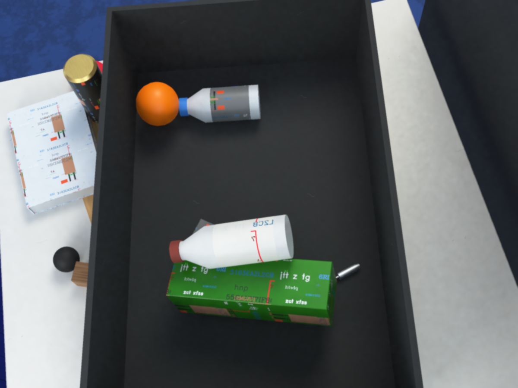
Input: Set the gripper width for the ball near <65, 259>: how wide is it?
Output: About 3.5cm.
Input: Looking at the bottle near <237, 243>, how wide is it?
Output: Around 5.6cm across.
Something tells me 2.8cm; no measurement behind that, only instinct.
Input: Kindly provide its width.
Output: It's about 5.6cm across.
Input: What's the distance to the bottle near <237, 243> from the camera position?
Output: 82.3cm or so.
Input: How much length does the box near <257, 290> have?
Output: around 22.6cm
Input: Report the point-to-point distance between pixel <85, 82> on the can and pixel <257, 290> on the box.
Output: Roughly 42cm in a straight line.
